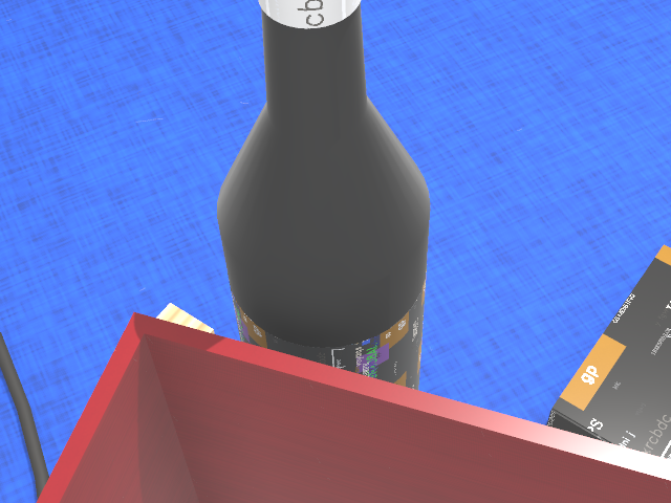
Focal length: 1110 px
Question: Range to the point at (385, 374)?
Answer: 433 millimeters

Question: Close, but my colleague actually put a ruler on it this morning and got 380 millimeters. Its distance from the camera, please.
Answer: 380 millimeters

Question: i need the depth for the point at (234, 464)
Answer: 400 millimeters

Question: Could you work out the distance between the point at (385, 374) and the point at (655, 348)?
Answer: 160 millimeters

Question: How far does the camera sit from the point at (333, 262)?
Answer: 323 millimeters

